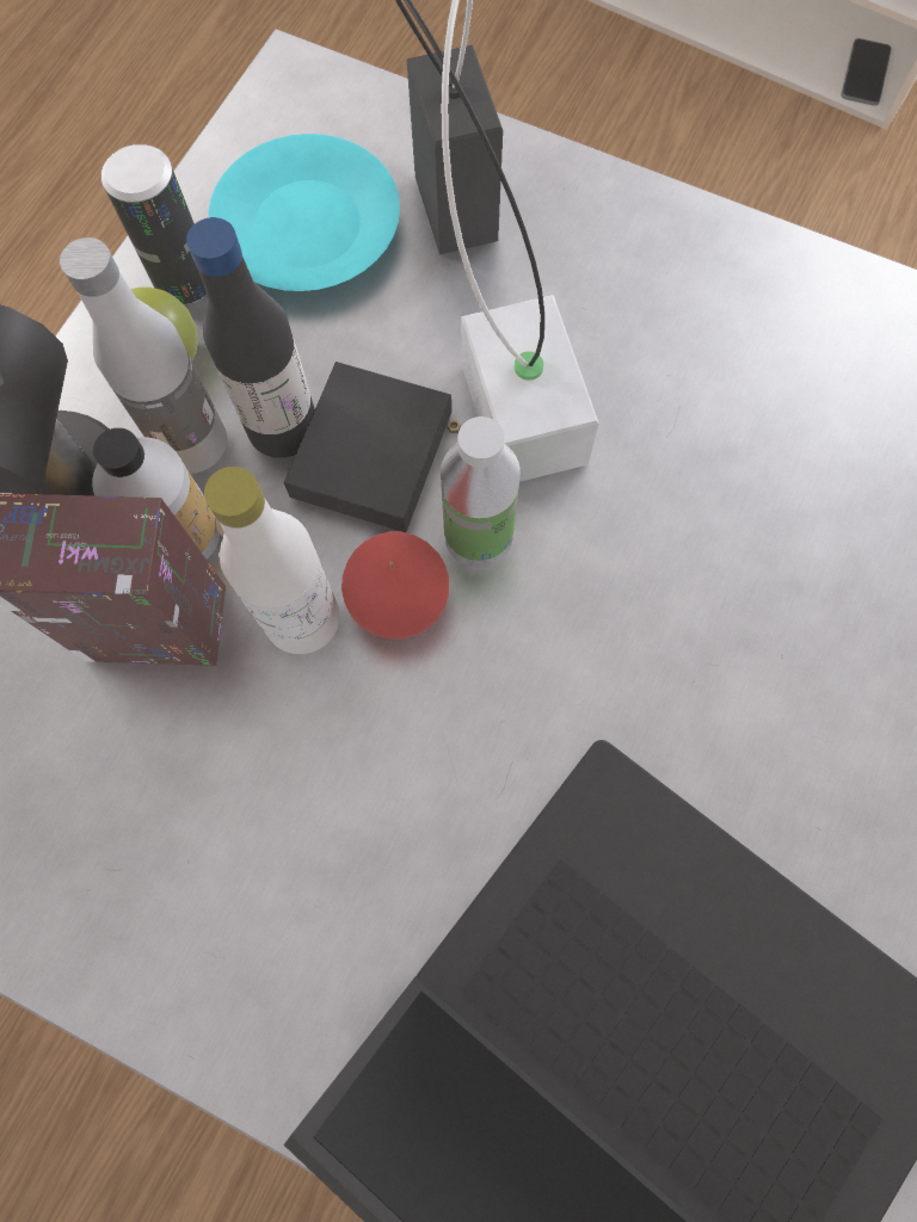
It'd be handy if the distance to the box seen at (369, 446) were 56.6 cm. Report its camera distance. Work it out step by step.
Real span ≈ 10.4 cm
Edge pixels: (310, 423), (430, 468)
Apparent span = sqrt((430 - 310)^2 + (468 - 423)^2) = 128 px
Focal length ≈ 950 px
Depth = focal length * real span / apparent span = 950 * 10.4 / 128 = 77.2 cm
